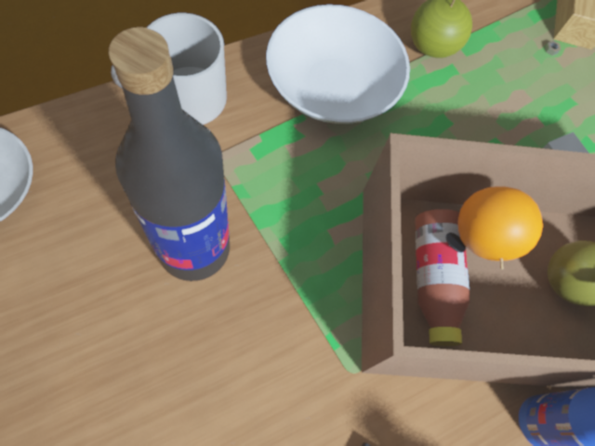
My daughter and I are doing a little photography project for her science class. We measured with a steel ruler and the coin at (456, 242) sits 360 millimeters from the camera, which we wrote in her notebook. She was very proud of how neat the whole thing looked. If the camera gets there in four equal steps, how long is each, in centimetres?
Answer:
9 cm
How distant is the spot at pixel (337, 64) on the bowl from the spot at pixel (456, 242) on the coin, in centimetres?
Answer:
19.9 cm
